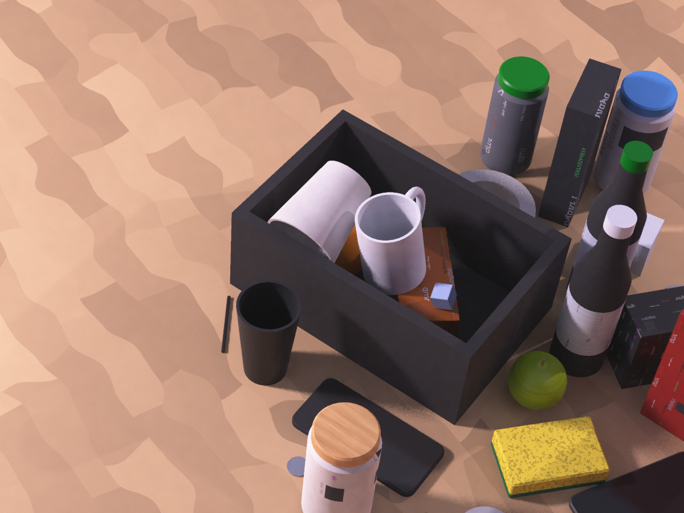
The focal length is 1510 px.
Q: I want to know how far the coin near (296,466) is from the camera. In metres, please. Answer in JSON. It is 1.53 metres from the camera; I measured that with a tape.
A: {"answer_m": 1.53}
